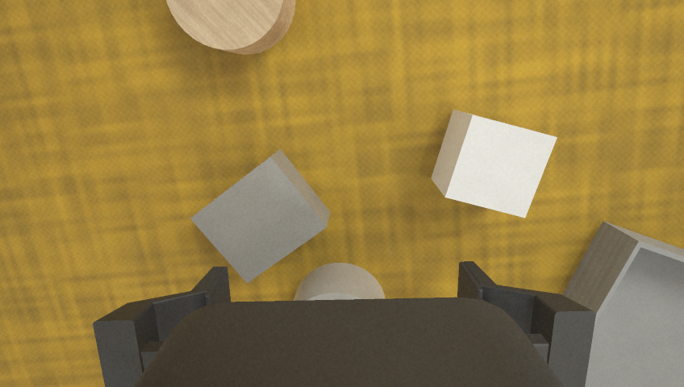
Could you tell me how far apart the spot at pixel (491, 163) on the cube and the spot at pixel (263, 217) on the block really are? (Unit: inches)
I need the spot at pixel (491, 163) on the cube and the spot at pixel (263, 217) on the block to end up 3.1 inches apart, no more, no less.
Around 3.6 inches, point to point.
